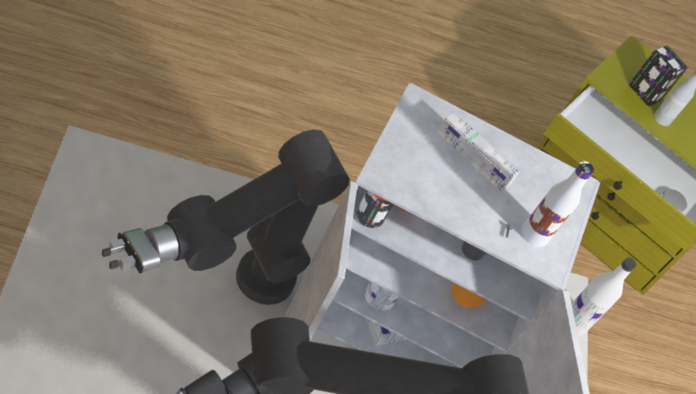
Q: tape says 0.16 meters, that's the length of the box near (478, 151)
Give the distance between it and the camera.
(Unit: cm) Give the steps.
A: True span = 16.0 cm (from the question)
Edges: (443, 120), (511, 182)
Span in the image = √((511 - 443)² + (182 - 120)²) = 92 px
Focal length ≈ 1090 px
Depth = focal length × true span / span in the image = 1090 × 16.0 / 92 = 189.6 cm
